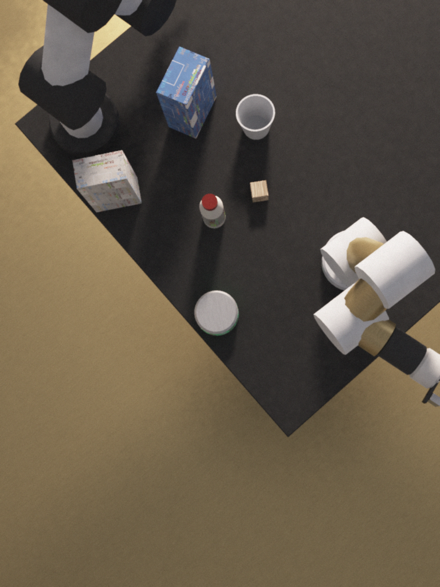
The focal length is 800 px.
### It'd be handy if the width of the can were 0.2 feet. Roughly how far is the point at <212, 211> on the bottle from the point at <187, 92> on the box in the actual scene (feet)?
It's about 0.7 feet.

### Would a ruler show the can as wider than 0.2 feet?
yes

